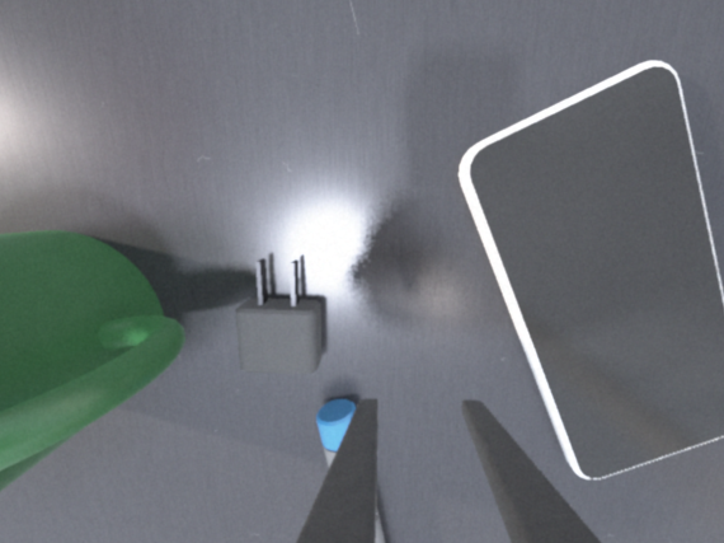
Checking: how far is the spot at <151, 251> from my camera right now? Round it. 5 inches.
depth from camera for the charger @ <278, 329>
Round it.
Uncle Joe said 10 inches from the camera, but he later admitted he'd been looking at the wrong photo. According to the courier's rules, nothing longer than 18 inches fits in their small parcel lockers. 5 inches.
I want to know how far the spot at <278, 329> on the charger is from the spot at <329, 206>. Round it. 2 inches.
